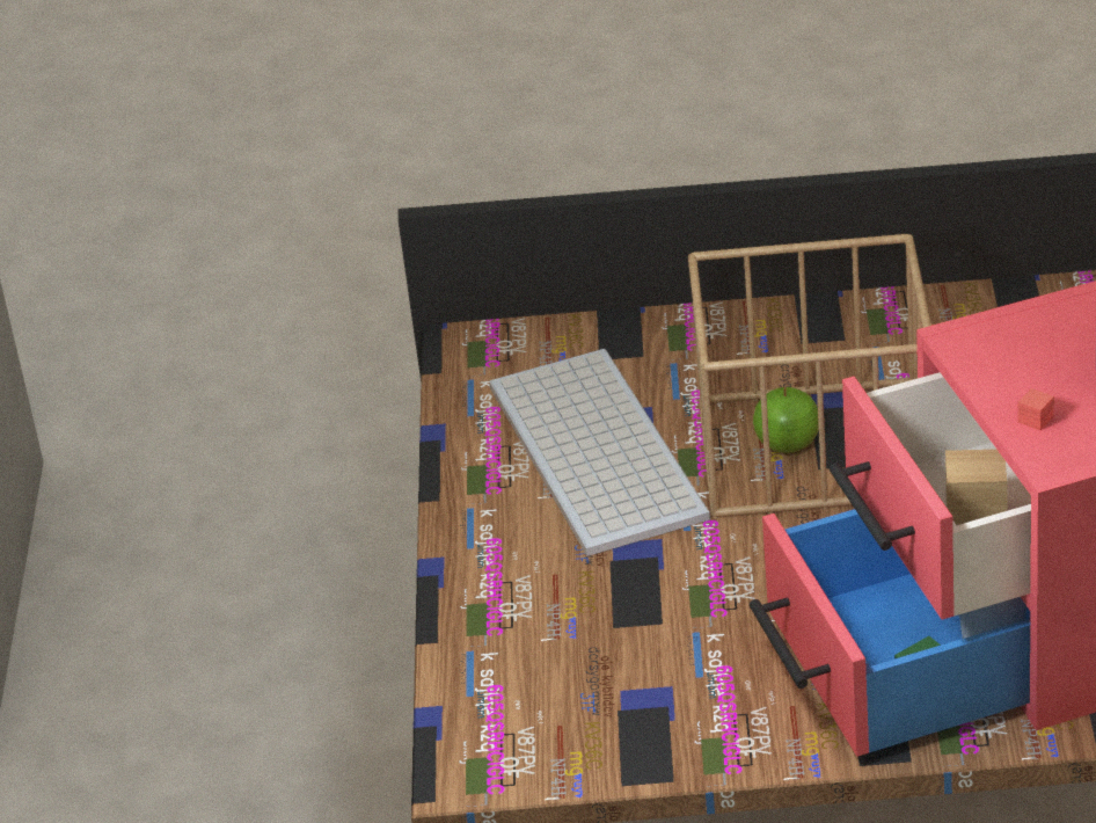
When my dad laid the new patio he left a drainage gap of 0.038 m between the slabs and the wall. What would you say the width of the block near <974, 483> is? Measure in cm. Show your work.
Distance: about 283.0 cm
Edge pixels: (947, 487), (1006, 486)
Apparent size = sqrt((1006 - 947)^2 + (487 - 486)^2) = 59 px
Focal length: about 3170 px
Physical size = distance * apparent size / focal length = 283.0 * 59 / 3170 = 5.3 cm
